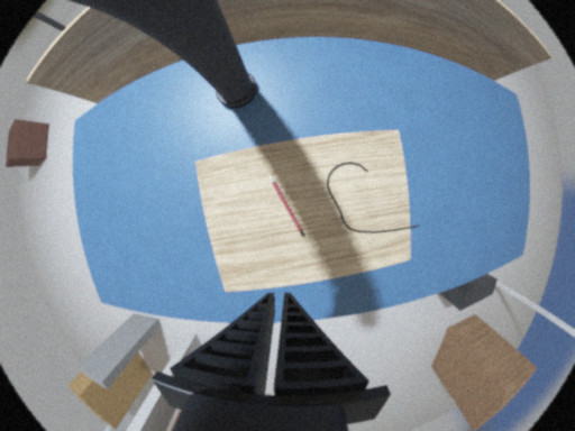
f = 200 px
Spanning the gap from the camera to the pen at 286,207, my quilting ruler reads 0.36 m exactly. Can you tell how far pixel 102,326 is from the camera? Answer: 1.161 m
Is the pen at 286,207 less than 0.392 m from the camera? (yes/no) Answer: Yes
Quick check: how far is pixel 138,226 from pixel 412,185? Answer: 0.614 m
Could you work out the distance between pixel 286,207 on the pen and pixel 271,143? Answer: 0.121 m
